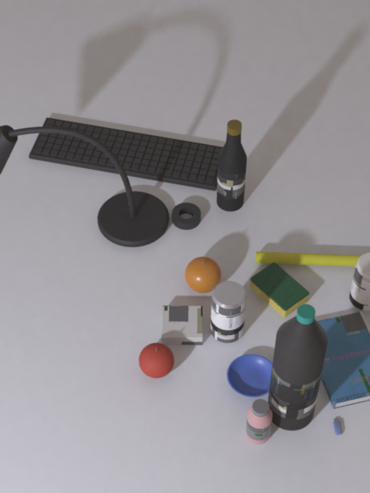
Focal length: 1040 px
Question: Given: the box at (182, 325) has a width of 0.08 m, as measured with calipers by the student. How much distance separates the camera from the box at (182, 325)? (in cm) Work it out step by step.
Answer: Physical size = 8.0 cm, as given
Opposite edges: (162, 325), (202, 325)
Size in the image = 202 - 162 = 40 px
Distance from the camera = focal length * physical size / size in the image = 1040 * 8.0 / 40 = 208.0 cm
